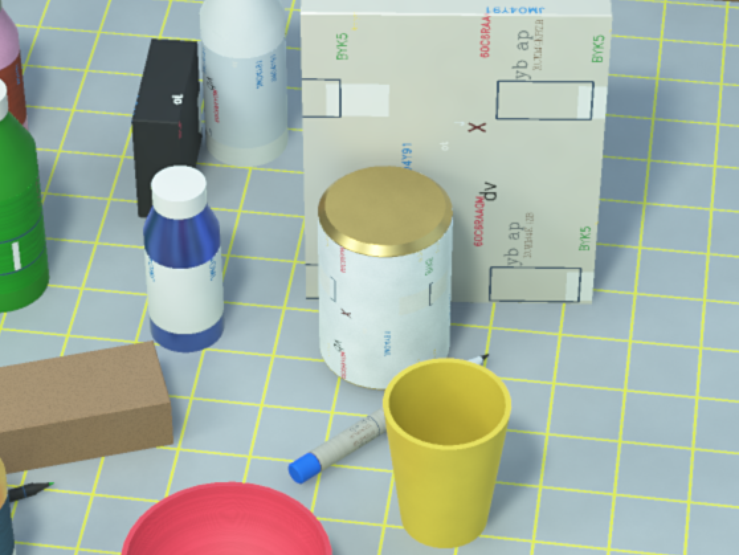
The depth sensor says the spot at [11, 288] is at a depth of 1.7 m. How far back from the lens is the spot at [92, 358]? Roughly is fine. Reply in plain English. The depth is 1.6 m.
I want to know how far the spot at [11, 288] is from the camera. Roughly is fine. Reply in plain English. 1.7 m from the camera.
